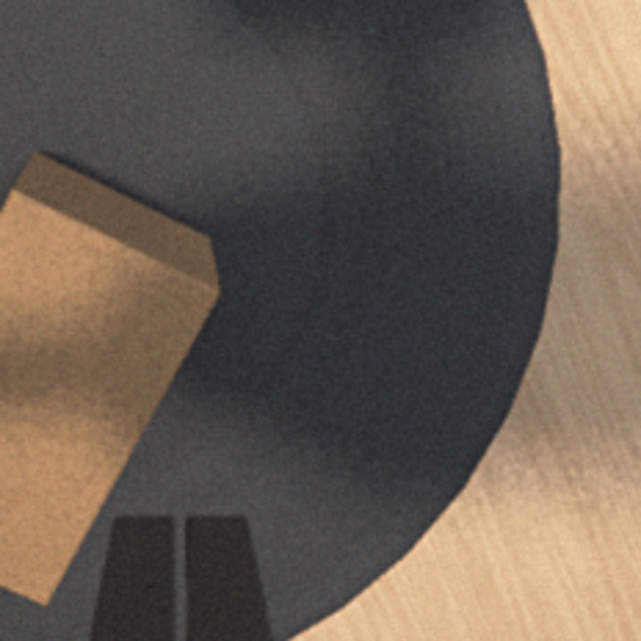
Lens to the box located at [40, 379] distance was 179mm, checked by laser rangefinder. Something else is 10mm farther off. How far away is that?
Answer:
189mm
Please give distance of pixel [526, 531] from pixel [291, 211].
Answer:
98mm
